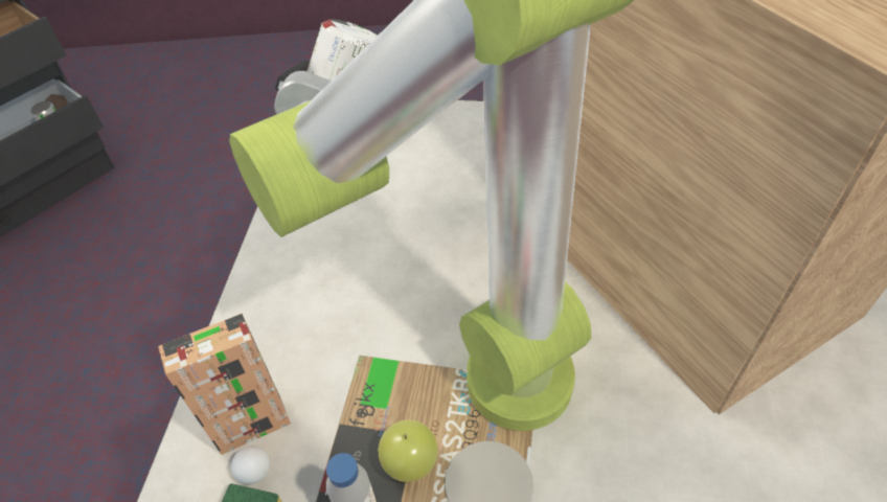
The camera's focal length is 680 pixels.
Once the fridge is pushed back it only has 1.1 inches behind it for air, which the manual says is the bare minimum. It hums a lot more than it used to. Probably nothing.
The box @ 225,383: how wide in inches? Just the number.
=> 3.5
